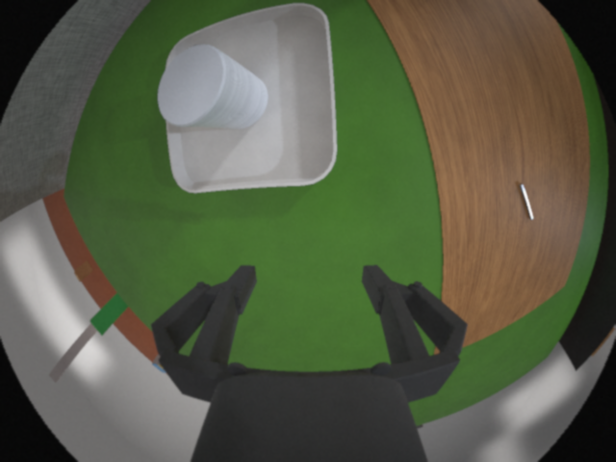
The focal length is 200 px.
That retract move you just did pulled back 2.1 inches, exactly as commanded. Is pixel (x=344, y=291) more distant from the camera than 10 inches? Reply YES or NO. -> NO
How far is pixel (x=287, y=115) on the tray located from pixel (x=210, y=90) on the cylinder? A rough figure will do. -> I get 3 inches.
